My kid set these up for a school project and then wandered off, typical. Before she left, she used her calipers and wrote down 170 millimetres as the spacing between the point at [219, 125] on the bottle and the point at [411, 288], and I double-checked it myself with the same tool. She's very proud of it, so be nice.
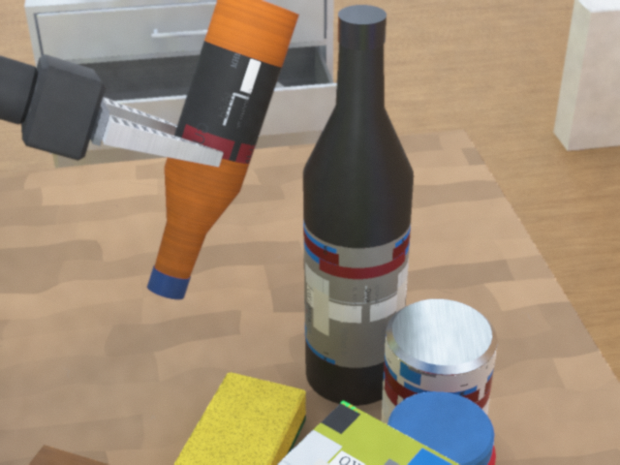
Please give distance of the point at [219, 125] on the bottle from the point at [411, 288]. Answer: 170 millimetres.
